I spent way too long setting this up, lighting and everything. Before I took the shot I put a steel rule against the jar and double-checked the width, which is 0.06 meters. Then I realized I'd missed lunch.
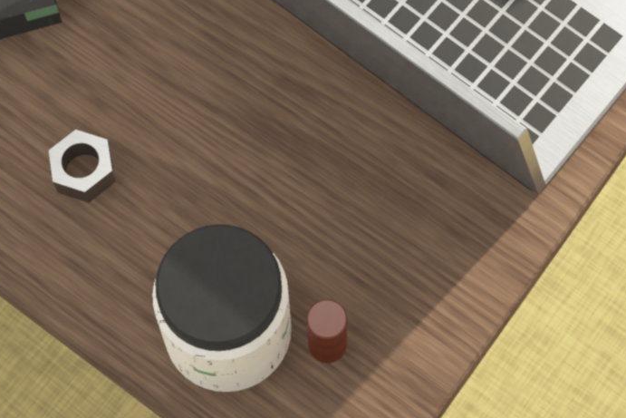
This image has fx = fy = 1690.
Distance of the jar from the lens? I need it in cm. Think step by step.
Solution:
Real size = 6.0 cm (your figure)
Edge pixels: (156, 314), (288, 301)
Apparent size = sqrt((288 - 156)**2 + (314 - 301)**2) = 133 px
Distance = focal length * real size / apparent size = 1690 * 6.0 / 133 = 76.2 cm
